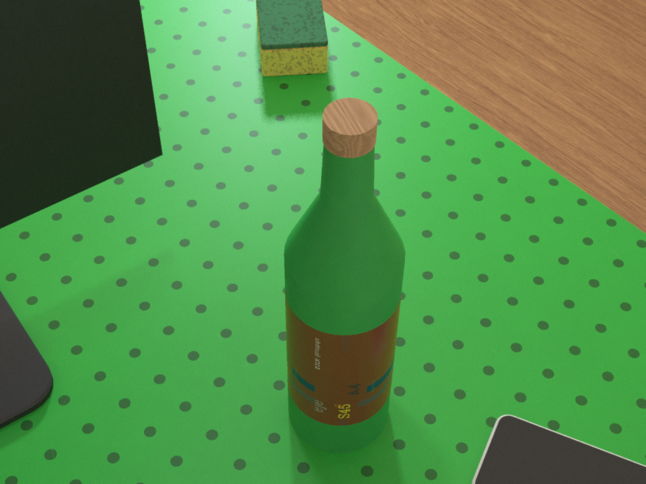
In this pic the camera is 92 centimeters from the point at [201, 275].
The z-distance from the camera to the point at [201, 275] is 92 centimeters.
